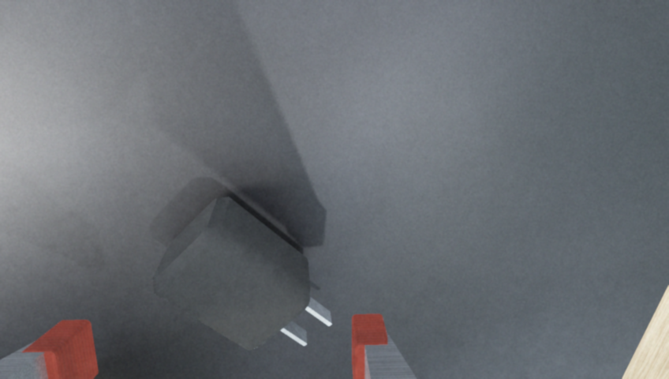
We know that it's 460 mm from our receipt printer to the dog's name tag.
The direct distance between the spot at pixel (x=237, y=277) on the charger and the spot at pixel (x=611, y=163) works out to 139 mm.
